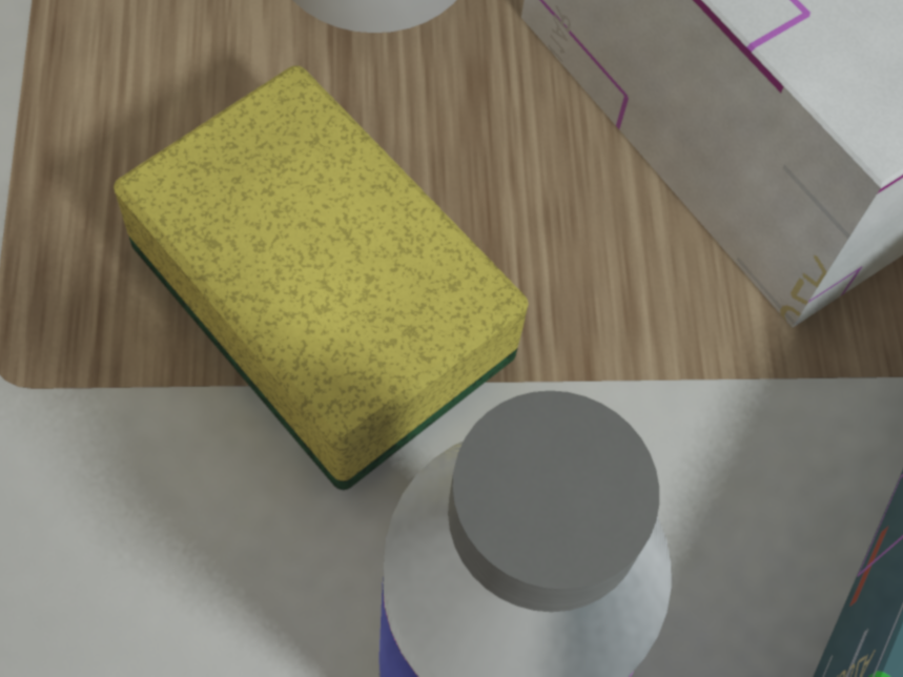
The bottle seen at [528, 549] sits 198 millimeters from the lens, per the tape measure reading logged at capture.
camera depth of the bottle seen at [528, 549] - 198 millimeters
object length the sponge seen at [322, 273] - 93 millimeters
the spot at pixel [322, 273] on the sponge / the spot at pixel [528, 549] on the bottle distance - 141 millimeters
